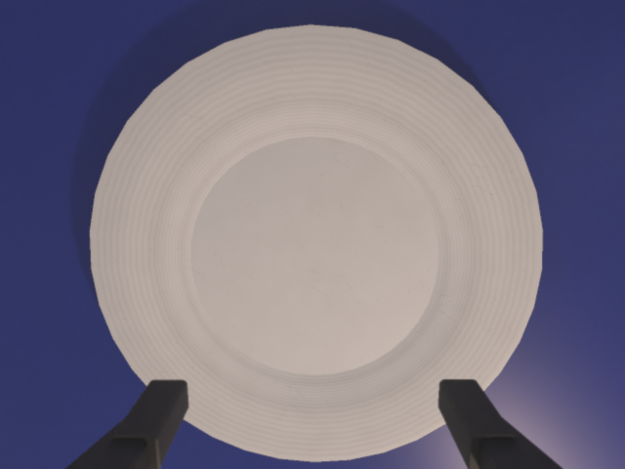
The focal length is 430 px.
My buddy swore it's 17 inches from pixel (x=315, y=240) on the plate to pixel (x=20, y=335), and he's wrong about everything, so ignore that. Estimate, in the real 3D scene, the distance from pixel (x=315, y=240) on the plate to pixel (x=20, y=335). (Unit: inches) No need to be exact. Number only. 8
